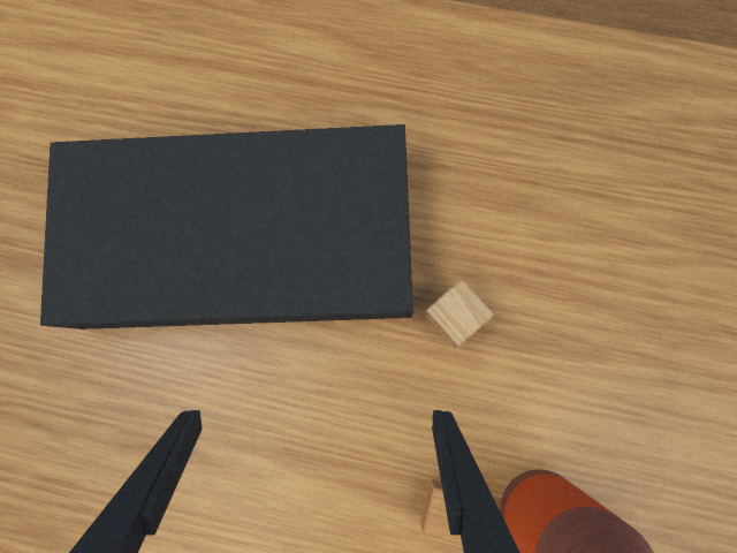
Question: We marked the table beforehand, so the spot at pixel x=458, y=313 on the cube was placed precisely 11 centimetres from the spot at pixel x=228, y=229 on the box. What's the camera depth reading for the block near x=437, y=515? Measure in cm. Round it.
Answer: 24 centimetres from the camera.

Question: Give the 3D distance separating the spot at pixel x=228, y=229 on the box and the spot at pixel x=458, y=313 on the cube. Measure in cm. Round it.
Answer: No need to estimate: it's 11 centimetres.

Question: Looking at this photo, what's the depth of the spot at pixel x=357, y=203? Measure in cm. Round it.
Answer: 25 centimetres from the camera.

